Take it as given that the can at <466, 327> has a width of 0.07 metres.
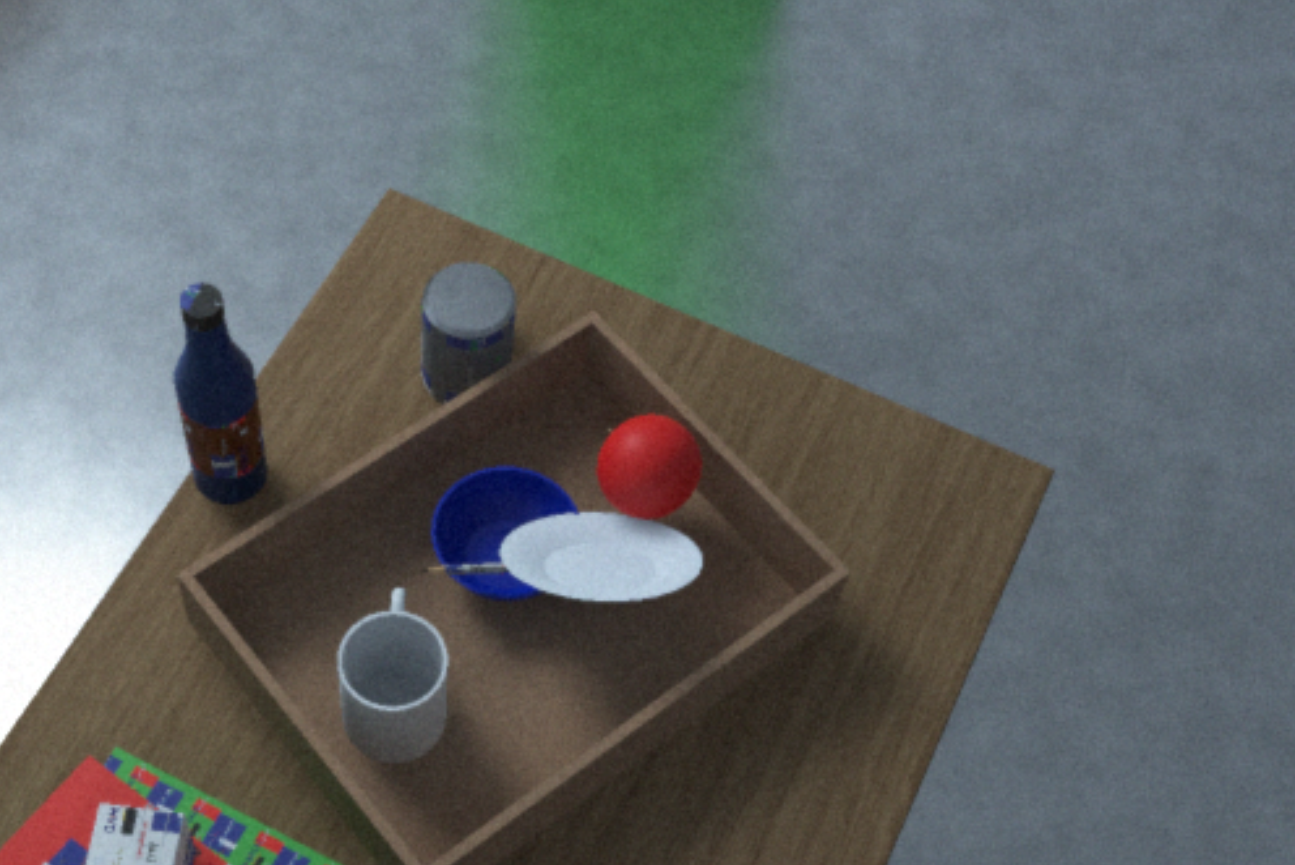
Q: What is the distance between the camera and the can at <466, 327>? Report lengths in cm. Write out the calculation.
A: True span ~ 7.0 cm, as given
Opposite edges: (424, 333), (513, 333)
Span in the image = 513 - 424 = 89 px
Focal length ~ 1850 px
Distance from the camera = focal length * true span / span in the image = 1850 * 7.0 / 89 = 145.5 cm
